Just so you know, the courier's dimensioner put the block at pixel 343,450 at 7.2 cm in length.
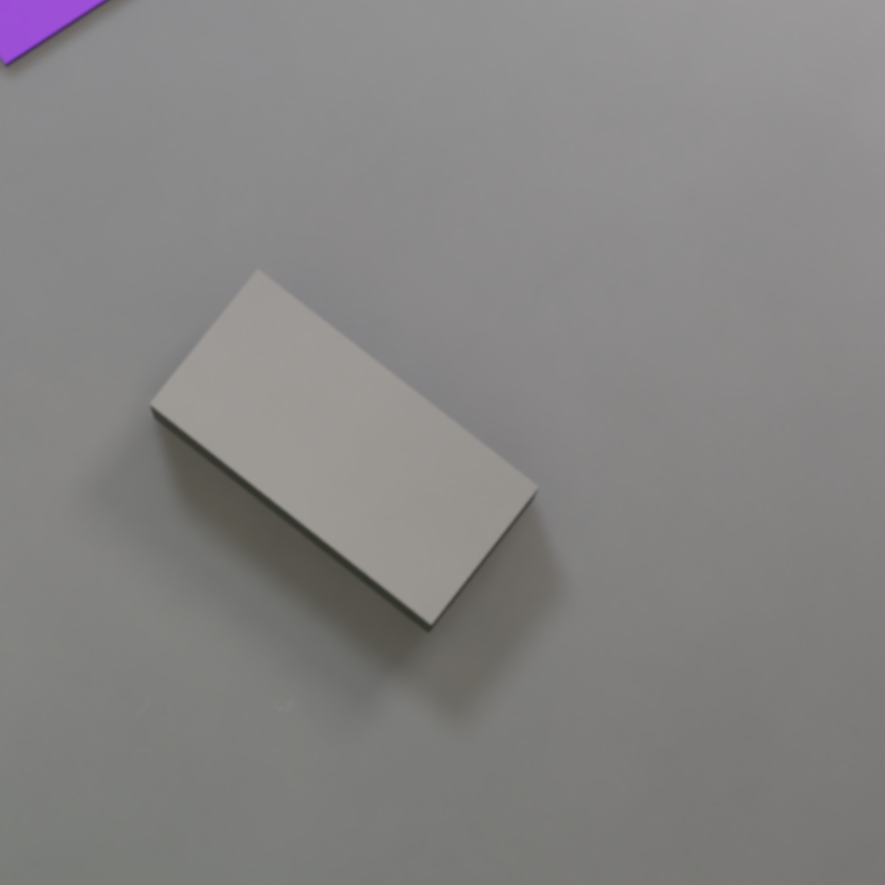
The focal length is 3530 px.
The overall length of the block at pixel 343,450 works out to 7.2 cm.
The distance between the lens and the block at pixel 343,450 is 70.9 cm.
